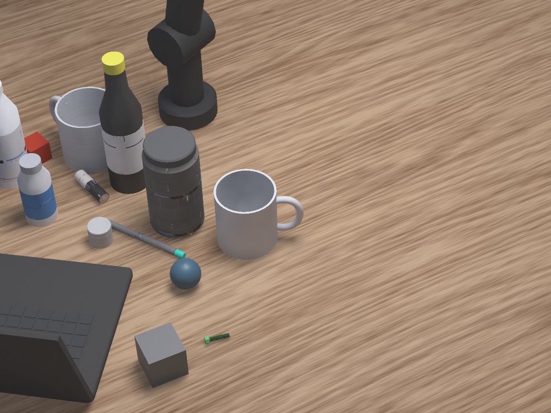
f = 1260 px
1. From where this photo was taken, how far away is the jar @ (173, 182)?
5.5 feet
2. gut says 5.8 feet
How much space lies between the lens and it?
5.5 feet
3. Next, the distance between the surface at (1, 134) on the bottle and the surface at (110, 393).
1.4 feet
